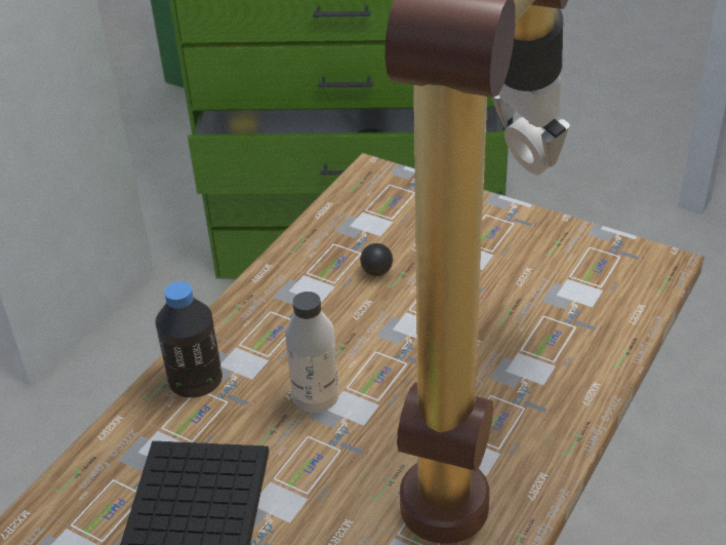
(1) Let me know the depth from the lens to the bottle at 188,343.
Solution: About 122.9 centimeters
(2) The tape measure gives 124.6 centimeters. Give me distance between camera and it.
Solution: 124.6 centimeters
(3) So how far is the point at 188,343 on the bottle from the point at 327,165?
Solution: About 135.6 centimeters
